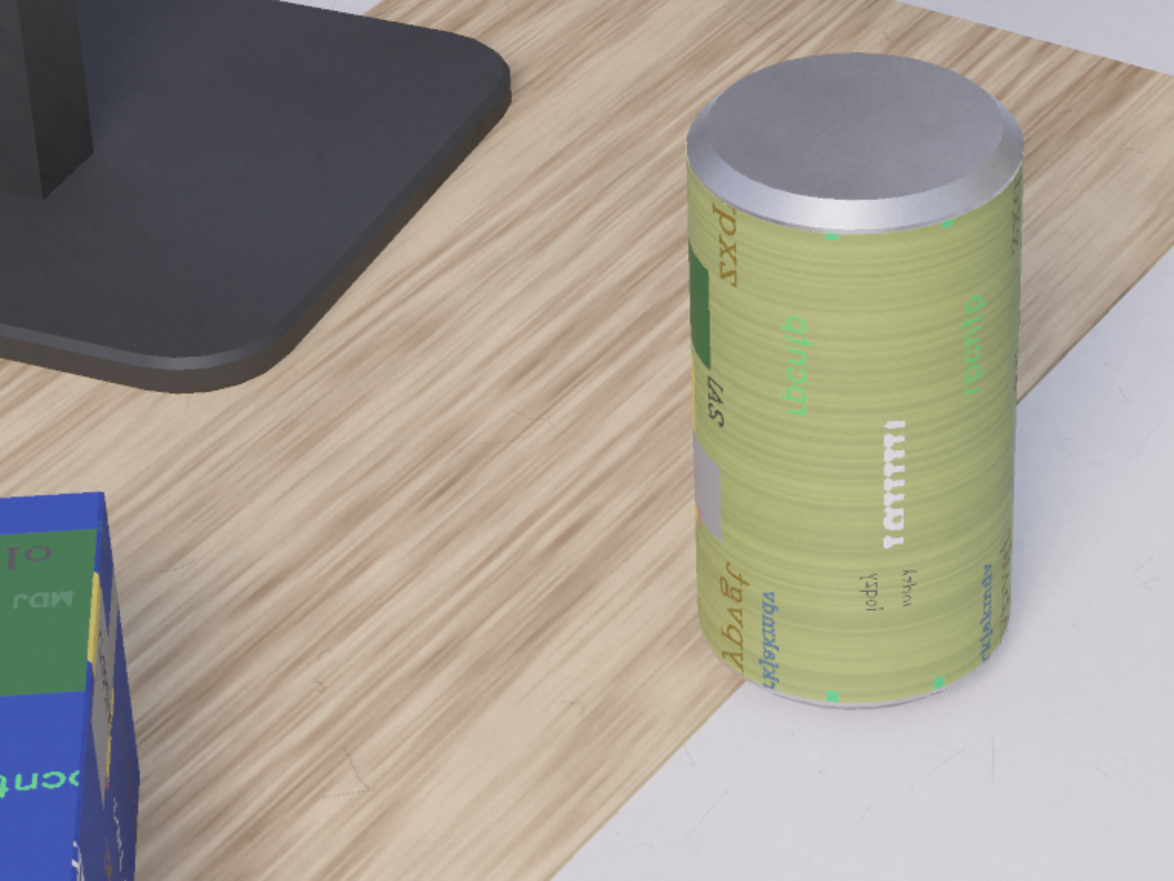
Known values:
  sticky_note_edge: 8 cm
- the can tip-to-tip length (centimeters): 13
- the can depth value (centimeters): 76
